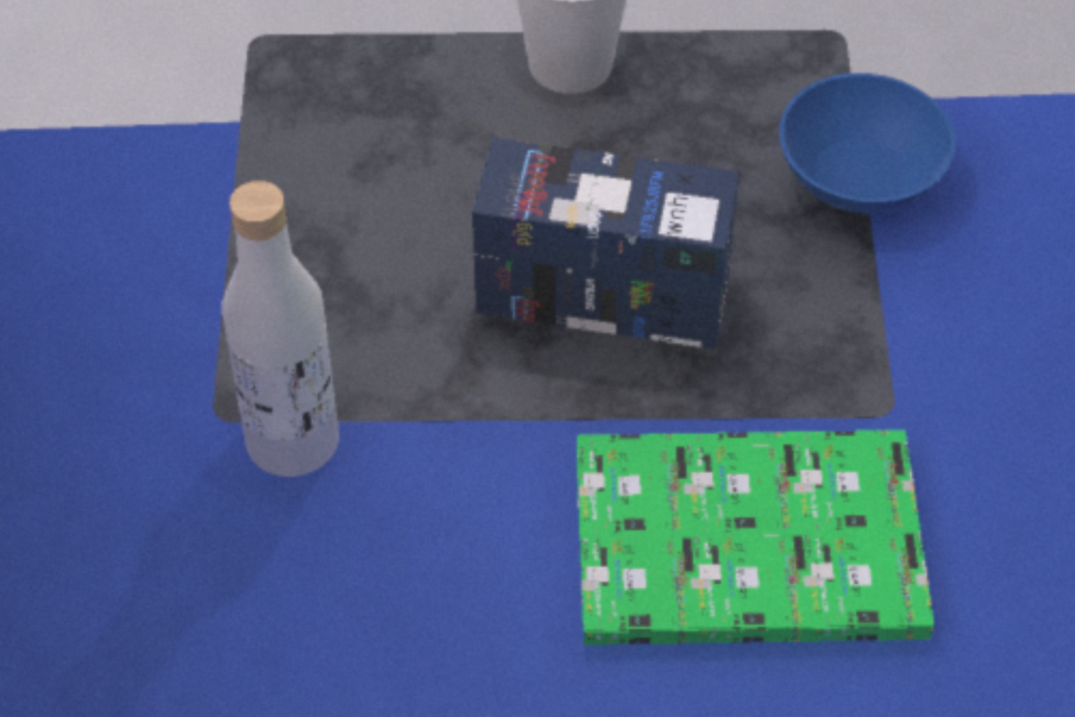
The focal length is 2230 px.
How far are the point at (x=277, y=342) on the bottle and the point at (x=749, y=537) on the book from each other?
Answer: Around 1 foot
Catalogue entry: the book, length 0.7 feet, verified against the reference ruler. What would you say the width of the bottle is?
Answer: Around 0.2 feet
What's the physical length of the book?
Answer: 0.7 feet
